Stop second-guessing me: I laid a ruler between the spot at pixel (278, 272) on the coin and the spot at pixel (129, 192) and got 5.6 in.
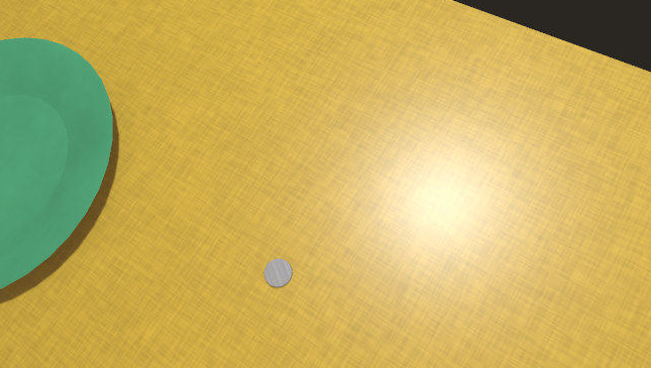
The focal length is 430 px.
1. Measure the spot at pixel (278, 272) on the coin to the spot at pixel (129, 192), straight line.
5.6 in
